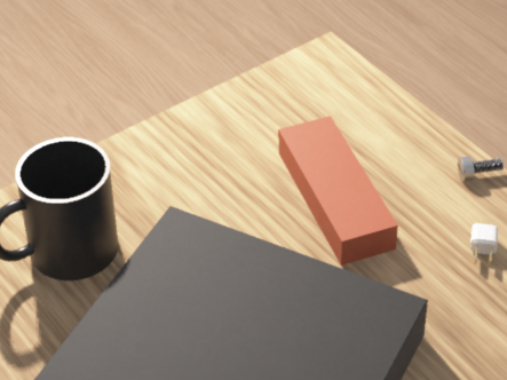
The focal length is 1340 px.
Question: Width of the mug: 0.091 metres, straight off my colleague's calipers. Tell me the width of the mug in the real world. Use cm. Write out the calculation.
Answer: Physical span ≈ 9.1 cm, as given
No estimate is needed, so the answer is 9.1 cm.
